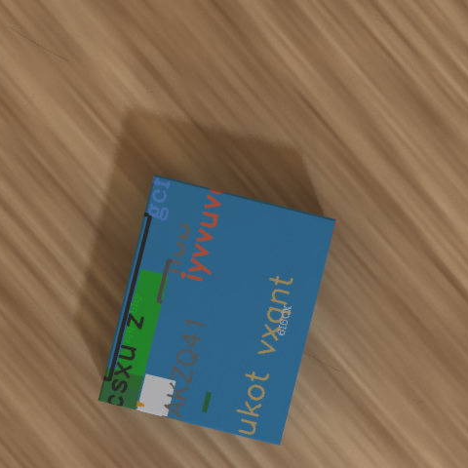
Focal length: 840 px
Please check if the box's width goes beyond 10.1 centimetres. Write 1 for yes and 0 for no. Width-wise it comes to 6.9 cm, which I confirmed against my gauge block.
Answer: 0
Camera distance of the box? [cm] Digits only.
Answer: 30.9
